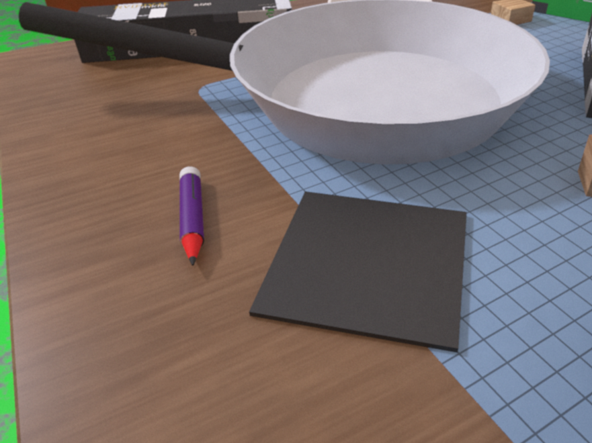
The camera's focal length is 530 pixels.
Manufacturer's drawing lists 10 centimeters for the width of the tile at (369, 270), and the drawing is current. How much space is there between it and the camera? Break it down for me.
Physical span: about 10.0 cm (from the question)
Opposite edges: (277, 249), (462, 282)
Span in pixels = sqrt((462 - 277)^2 + (282 - 249)^2) = 188 px
Depth = focal length * physical span / span in pixels = 530 * 10.0 / 188 = 28.2 cm
